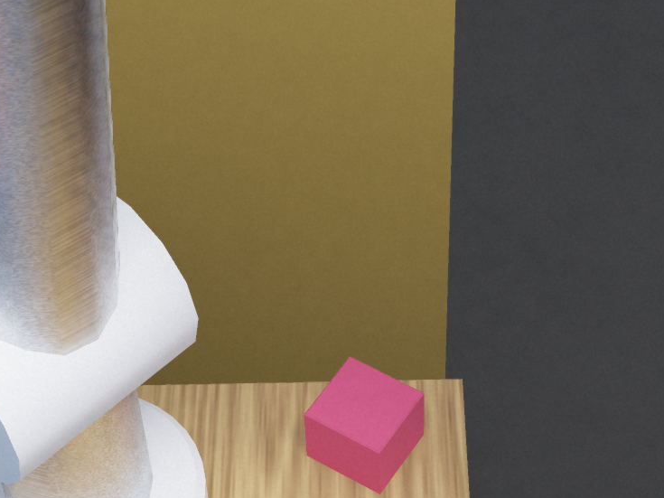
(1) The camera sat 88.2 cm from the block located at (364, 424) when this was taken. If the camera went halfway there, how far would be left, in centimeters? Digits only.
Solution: 44.1
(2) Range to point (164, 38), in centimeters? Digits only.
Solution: 116.4
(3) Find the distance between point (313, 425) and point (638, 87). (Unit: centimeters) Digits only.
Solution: 148.7
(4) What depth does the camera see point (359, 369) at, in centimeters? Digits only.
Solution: 90.3
